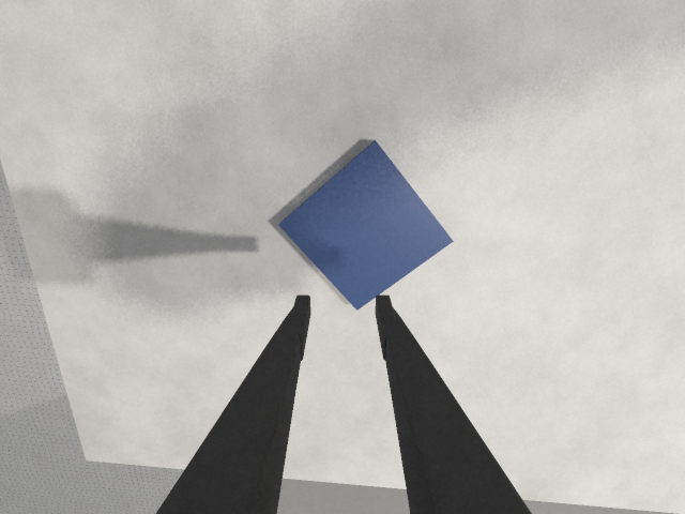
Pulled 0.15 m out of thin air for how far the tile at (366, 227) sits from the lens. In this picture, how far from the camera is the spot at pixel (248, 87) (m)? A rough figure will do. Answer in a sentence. The camera is 0.19 m from the spot at pixel (248, 87).
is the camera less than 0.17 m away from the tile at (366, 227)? no
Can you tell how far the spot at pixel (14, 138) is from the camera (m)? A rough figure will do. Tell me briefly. 0.21 m.
